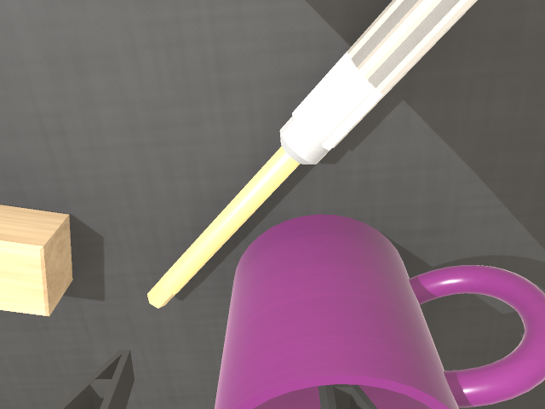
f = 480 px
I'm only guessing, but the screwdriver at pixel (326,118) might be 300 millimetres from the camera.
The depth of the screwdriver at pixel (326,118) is 144 millimetres.
